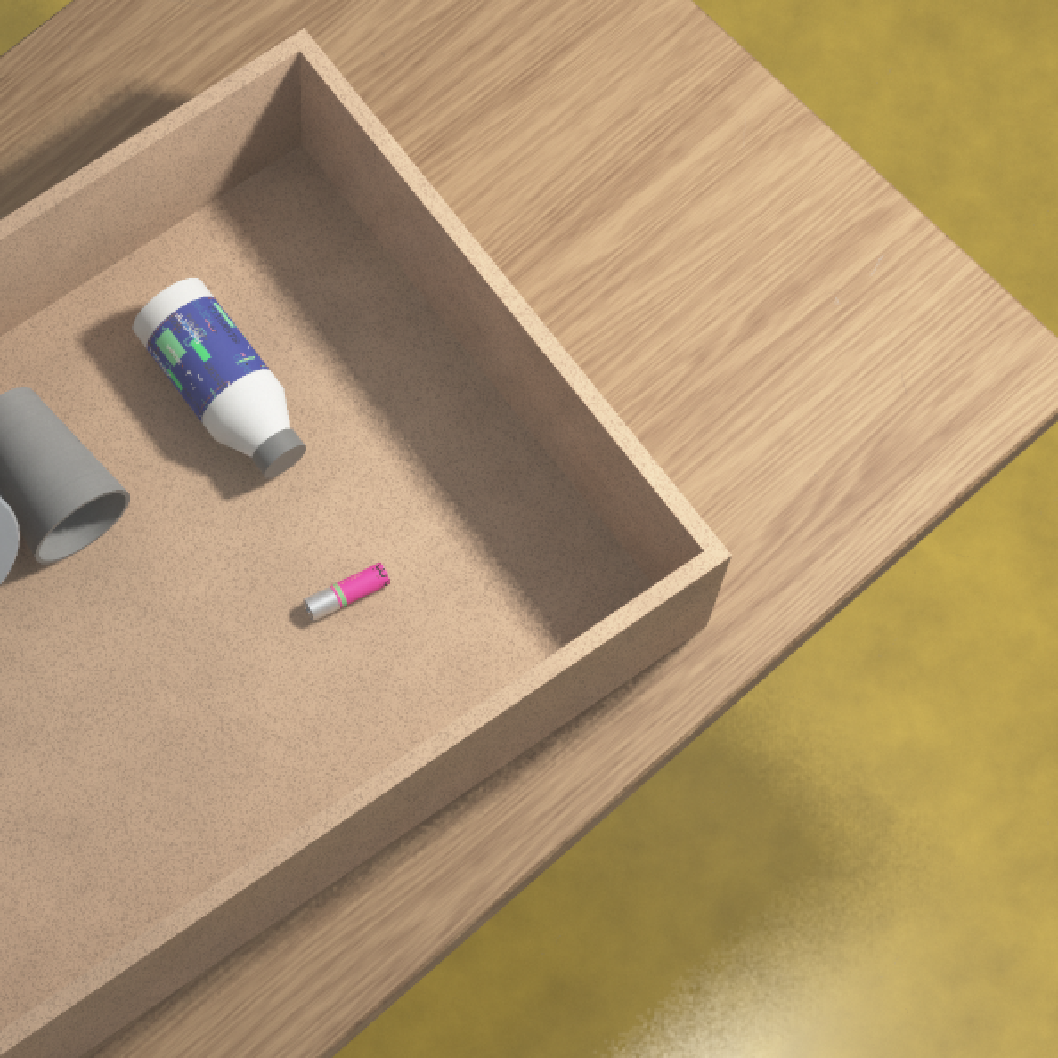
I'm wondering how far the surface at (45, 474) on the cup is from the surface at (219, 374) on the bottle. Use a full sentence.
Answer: The distance from the surface at (219, 374) on the bottle to the surface at (45, 474) on the cup is 0.12m.
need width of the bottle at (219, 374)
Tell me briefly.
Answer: Measured across, the bottle at (219, 374) comes to 0.05m.
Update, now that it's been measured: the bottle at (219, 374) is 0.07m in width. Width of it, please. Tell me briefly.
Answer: The width of the bottle at (219, 374) is 0.07m.
